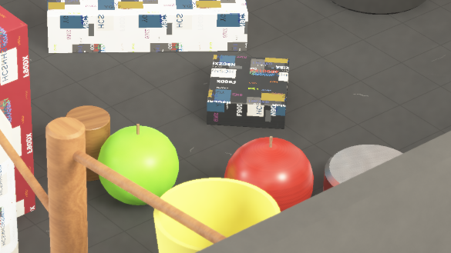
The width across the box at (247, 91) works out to 0.07m.
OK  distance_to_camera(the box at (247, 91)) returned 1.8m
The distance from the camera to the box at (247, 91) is 1.8m.
